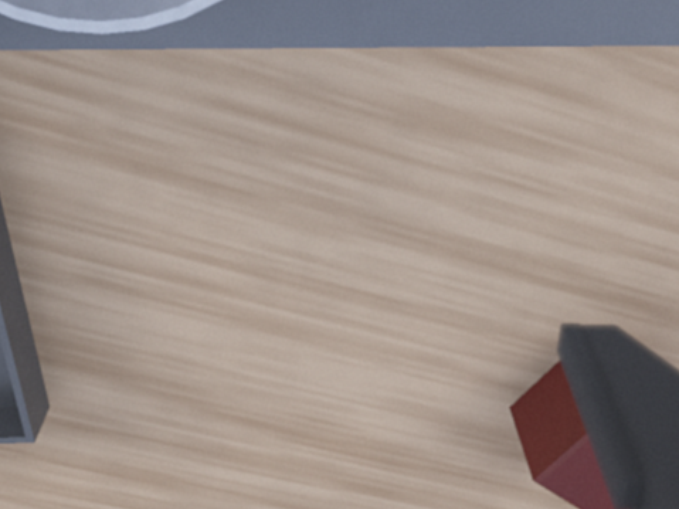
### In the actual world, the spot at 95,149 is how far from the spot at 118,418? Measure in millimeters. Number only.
111

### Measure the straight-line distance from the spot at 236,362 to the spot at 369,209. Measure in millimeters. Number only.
79

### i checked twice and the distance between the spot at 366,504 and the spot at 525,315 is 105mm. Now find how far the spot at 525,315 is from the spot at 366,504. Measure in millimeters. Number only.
105

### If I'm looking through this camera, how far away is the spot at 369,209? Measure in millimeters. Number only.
280

